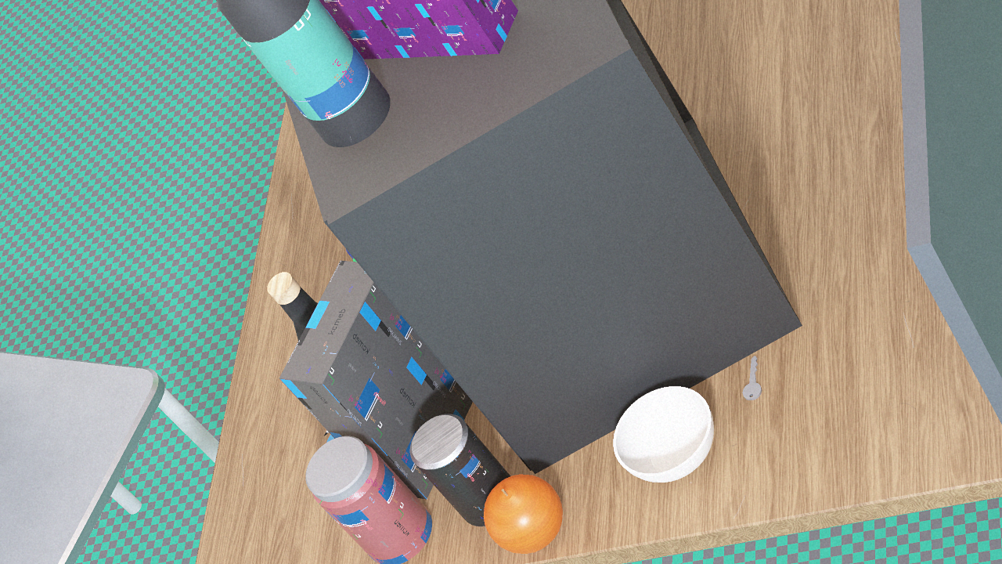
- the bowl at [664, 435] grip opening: 0.1 metres
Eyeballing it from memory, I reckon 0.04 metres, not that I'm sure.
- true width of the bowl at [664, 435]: 0.1 metres
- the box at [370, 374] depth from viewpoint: 2.29 metres
